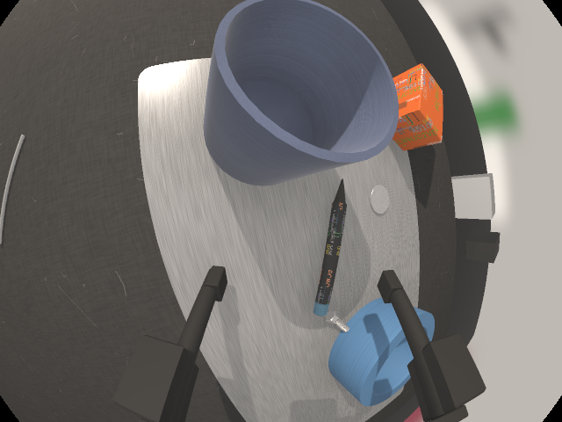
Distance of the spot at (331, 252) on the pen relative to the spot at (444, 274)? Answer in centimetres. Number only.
23.9

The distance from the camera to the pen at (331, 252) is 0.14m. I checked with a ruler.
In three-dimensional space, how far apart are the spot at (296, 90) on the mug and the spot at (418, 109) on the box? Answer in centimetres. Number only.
9.9

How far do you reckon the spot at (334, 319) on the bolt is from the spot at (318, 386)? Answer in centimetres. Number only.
9

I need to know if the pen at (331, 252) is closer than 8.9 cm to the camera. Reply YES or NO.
NO.

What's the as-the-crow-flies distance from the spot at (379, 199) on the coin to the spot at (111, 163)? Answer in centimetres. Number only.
20.3

